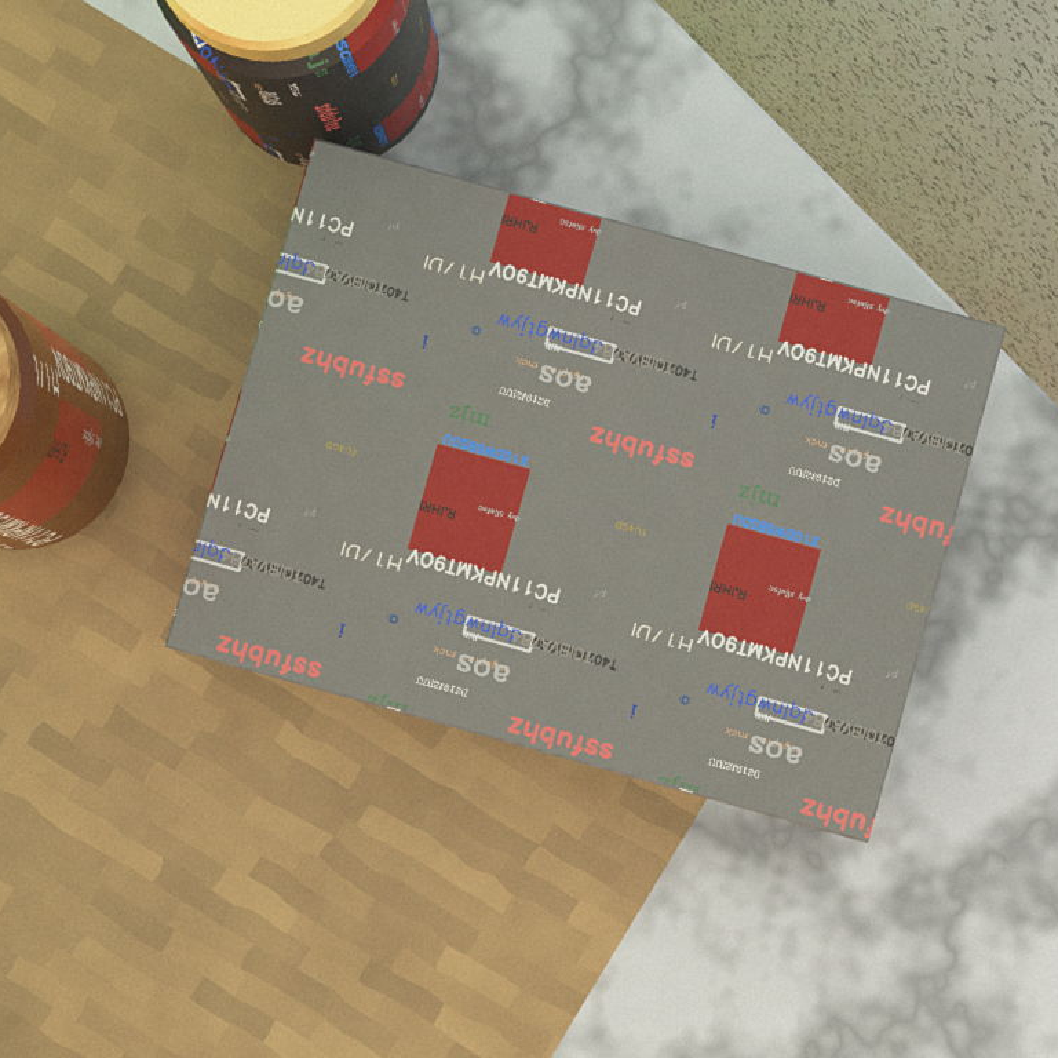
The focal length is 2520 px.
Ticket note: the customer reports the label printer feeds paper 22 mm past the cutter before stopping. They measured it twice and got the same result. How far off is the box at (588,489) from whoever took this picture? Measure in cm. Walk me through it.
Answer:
True span ≈ 21.3 cm
Edge pixels: (239, 394), (936, 585)
Span in the image = sqrt((936 - 239)^2 + (585 - 394)^2) = 723 px
Distance from the camera = focal length * true span / span in the image = 2520 * 21.3 / 723 = 74.2 cm
